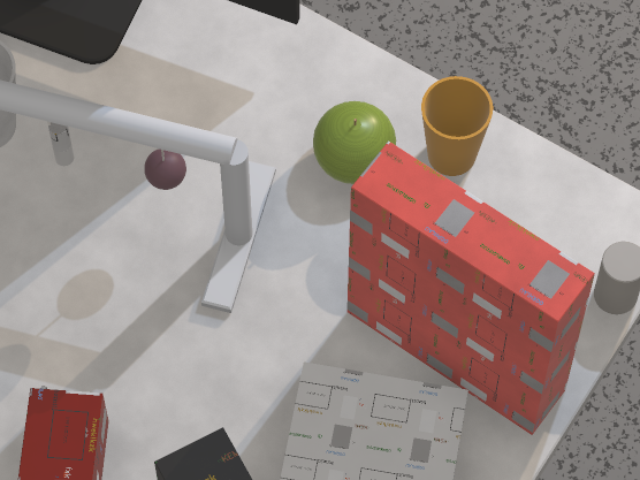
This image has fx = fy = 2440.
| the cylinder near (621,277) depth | 7.5 ft |
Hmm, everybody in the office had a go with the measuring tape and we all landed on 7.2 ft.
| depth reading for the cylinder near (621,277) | 7.2 ft |
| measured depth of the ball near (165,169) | 7.2 ft |
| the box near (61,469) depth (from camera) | 7 ft |
